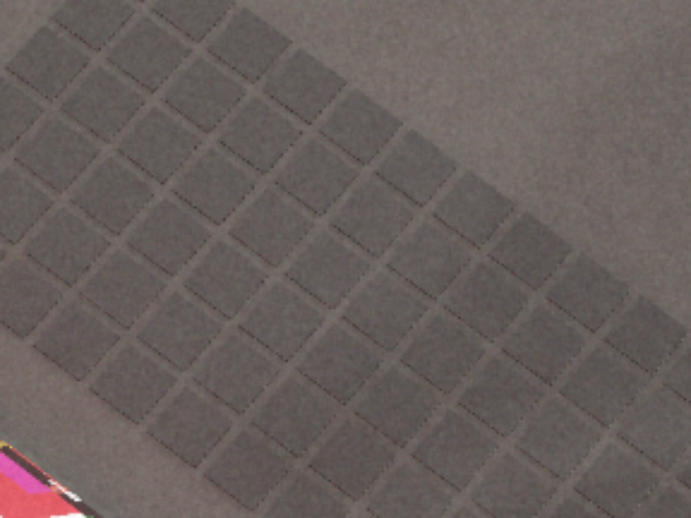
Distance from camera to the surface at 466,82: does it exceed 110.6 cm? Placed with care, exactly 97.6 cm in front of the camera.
no

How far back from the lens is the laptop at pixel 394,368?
94.9 cm

